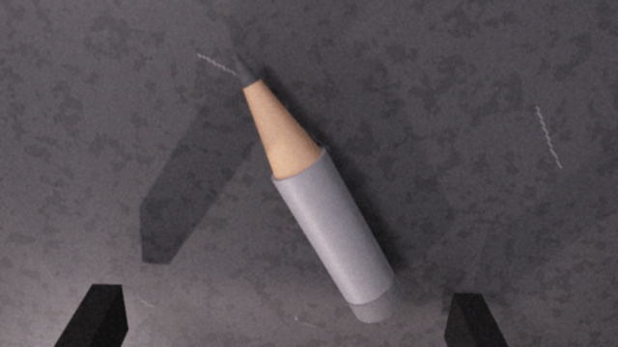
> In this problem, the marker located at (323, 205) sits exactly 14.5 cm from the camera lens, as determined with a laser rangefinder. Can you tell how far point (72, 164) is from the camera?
Point (72, 164) is at a depth of 16.2 cm.
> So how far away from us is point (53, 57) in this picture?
Point (53, 57) has a depth from the camera of 14.8 cm.
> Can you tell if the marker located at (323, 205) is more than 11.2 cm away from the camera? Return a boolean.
true
